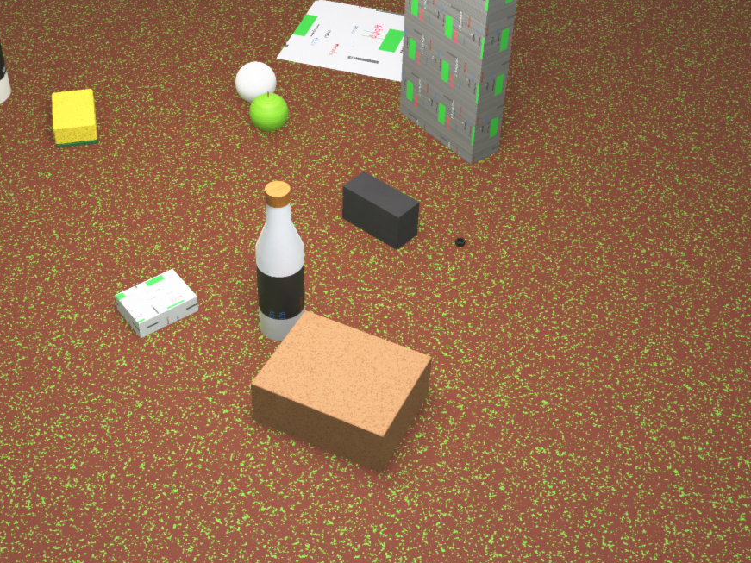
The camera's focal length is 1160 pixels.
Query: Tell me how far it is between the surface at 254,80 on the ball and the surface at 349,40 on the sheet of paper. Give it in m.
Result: Around 0.26 m
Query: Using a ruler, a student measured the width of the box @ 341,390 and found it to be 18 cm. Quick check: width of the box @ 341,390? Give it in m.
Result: 0.18 m
